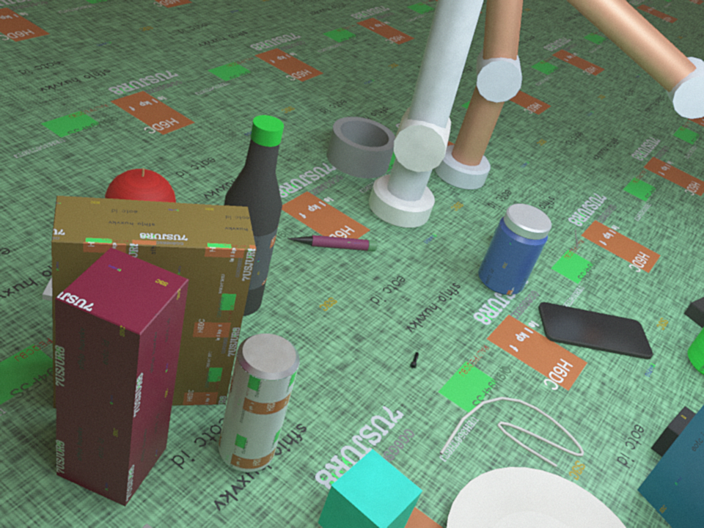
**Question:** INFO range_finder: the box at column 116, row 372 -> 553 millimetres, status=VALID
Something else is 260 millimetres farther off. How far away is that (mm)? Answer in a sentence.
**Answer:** Going by the figure you gave, it's 813 millimetres.

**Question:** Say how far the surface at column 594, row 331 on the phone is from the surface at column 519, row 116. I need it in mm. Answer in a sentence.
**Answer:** A string stretched from the surface at column 594, row 331 on the phone to the surface at column 519, row 116 would measure 598 millimetres.

